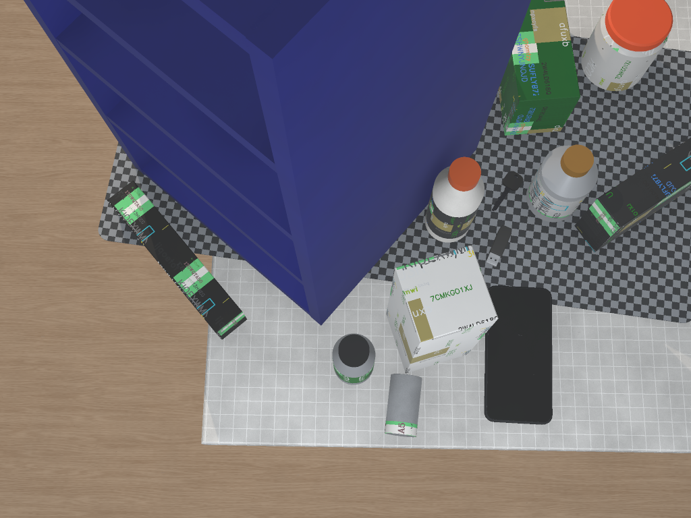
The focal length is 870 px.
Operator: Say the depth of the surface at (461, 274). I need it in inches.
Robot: 29.2
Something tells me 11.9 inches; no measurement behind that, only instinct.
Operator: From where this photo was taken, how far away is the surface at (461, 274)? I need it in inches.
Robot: 29.2
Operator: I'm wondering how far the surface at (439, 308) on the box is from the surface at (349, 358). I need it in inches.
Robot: 5.1
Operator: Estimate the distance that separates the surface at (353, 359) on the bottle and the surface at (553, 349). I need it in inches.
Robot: 9.4
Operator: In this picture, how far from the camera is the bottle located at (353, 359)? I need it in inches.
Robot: 32.4
